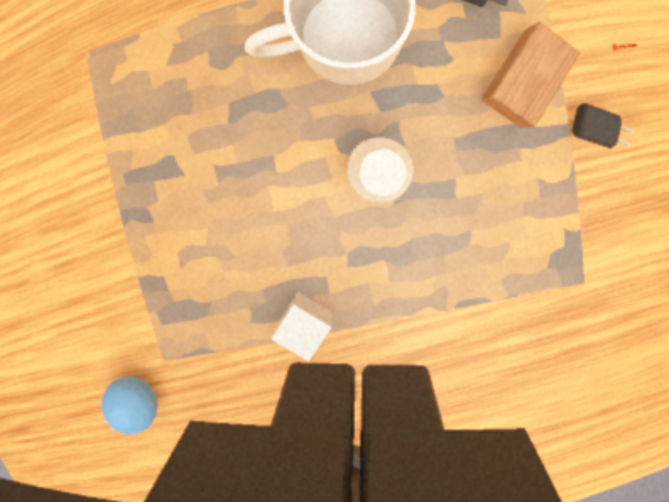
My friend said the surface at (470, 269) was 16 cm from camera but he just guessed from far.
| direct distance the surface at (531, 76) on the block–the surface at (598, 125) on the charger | 8 cm |
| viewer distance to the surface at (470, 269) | 45 cm |
